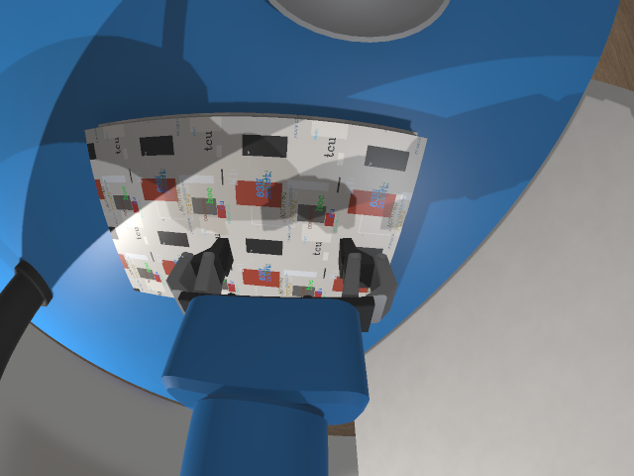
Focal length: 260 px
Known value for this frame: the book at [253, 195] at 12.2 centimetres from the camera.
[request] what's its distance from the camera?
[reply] 12.2 centimetres.
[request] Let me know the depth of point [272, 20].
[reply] 8.5 centimetres.
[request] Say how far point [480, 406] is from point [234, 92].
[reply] 45.3 centimetres.
